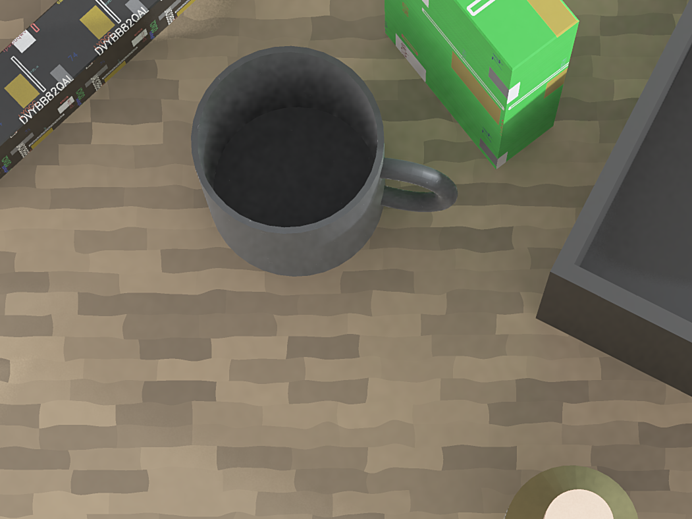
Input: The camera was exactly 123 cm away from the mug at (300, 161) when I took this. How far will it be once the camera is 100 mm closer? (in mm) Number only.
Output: 1130
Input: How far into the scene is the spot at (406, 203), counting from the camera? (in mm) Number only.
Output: 1199
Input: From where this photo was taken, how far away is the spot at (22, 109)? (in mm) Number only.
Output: 1197
